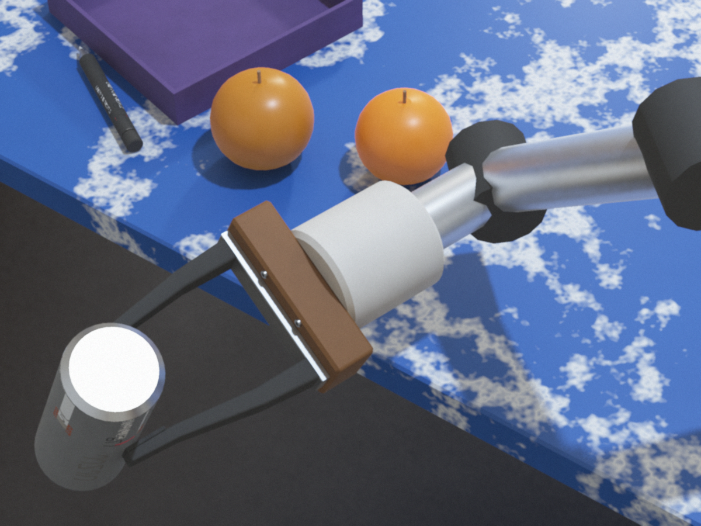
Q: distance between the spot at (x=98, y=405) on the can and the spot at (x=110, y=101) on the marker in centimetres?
About 42.1 cm
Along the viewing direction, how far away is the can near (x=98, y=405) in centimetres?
About 81 cm
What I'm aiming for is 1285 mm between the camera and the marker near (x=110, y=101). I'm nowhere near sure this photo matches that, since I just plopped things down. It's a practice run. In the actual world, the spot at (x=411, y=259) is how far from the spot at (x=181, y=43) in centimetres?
About 38.3 cm
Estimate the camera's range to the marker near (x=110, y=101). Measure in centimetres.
About 118.4 cm
